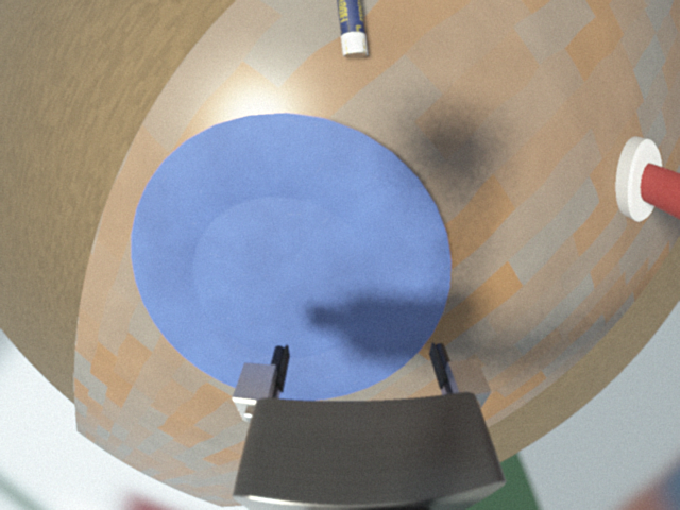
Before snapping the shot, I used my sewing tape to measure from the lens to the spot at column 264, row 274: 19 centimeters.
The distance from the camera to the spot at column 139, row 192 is 16.3 centimeters.
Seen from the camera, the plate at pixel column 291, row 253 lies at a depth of 18.3 centimeters.
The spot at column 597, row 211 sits 17.7 centimeters from the camera.
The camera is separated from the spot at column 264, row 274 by 19 centimeters.
